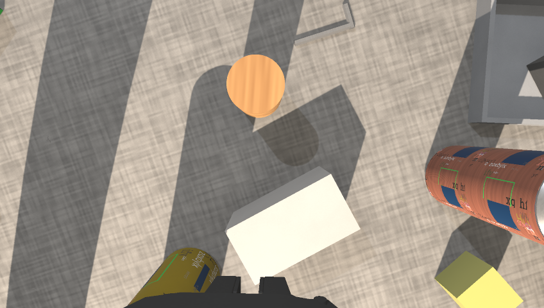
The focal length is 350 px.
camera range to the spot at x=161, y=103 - 300 mm
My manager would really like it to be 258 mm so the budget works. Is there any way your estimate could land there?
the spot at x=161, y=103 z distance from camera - 300 mm
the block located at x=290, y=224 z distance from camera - 247 mm
